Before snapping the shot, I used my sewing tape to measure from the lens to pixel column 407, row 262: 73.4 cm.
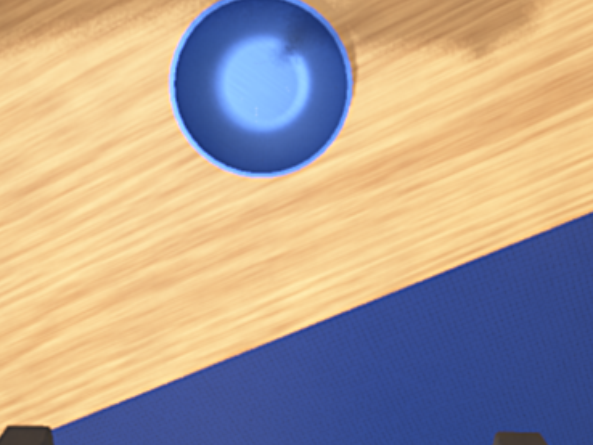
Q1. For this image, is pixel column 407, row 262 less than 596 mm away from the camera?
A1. no

